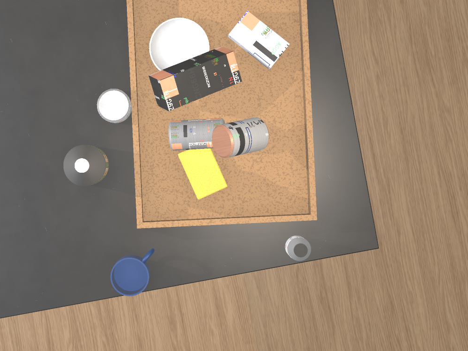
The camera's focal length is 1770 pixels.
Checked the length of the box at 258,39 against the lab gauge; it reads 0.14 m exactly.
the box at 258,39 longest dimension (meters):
0.14
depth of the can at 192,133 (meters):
4.64
